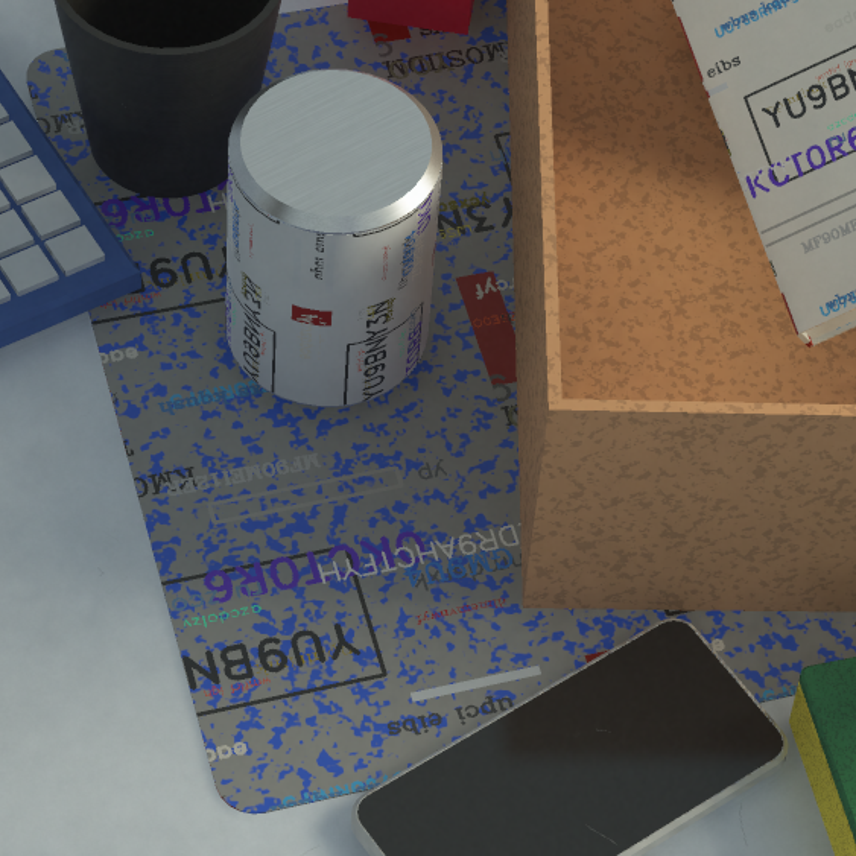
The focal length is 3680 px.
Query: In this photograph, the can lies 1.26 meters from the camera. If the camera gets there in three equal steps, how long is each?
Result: 0.42 meters
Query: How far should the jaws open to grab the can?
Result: 0.07 meters
